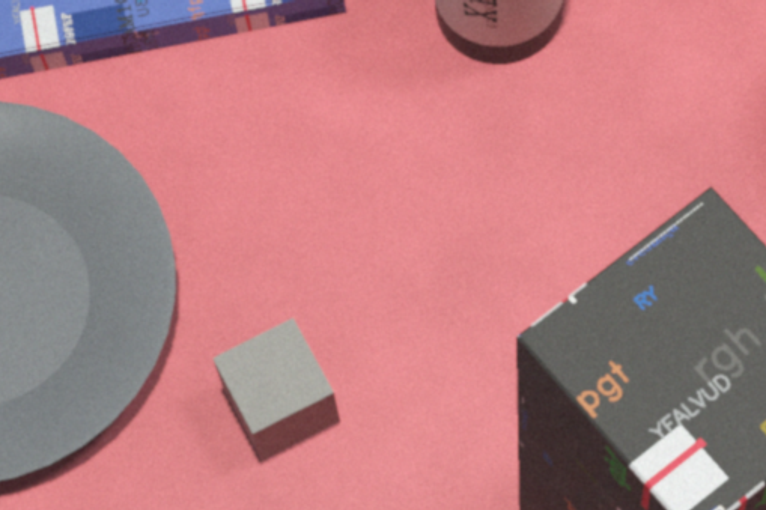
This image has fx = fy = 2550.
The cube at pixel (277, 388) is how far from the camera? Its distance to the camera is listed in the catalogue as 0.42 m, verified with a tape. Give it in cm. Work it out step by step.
Depth ≈ 42.0 cm, as given
No estimate is needed, so the answer is 42.0 cm.
